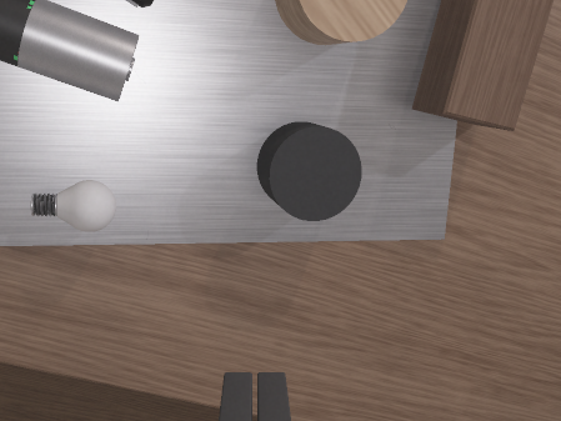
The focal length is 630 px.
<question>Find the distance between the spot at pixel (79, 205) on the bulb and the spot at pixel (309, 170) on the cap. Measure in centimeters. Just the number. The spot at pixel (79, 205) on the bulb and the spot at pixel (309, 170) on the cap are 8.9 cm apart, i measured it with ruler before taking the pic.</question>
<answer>8.9</answer>
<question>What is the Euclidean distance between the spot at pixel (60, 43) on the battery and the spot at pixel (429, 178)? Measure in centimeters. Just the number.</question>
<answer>16.6</answer>
